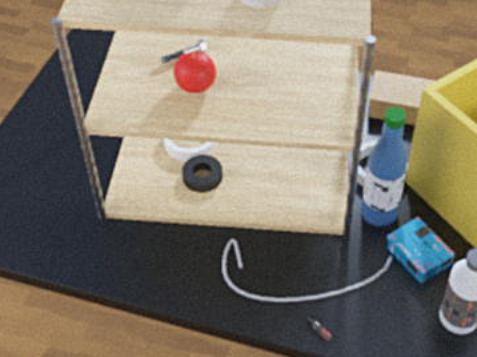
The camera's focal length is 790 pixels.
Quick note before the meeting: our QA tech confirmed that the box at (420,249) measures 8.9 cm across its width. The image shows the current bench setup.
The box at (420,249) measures 8.9 cm across.
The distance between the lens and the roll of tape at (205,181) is 130.1 cm.
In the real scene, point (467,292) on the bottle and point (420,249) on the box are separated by 15 cm, point to point.
